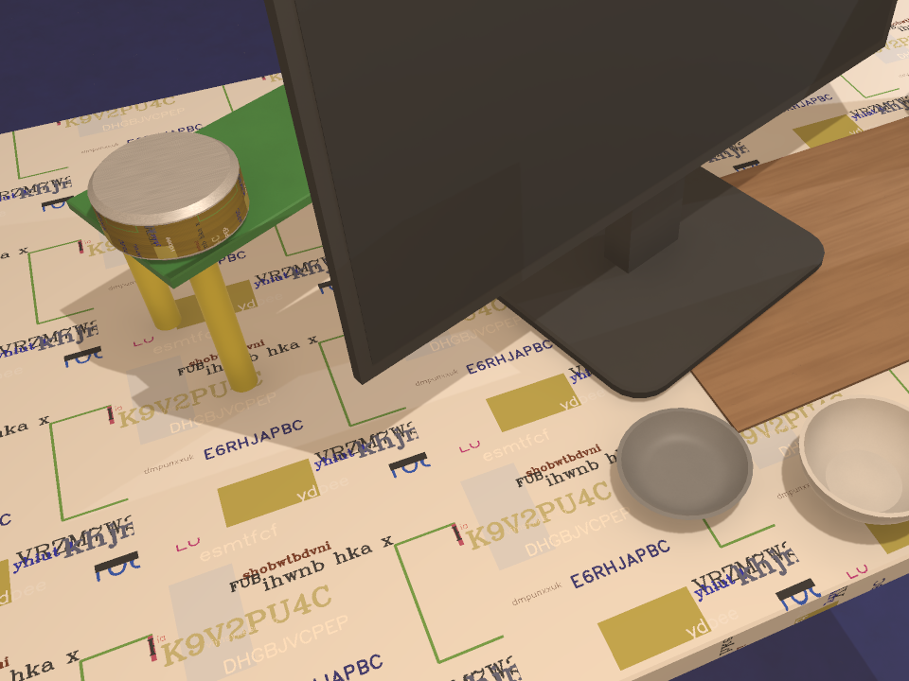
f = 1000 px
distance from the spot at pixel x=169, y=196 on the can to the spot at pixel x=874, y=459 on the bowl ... 456 mm.
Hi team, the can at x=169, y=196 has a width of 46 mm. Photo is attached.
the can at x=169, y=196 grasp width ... 46 mm.
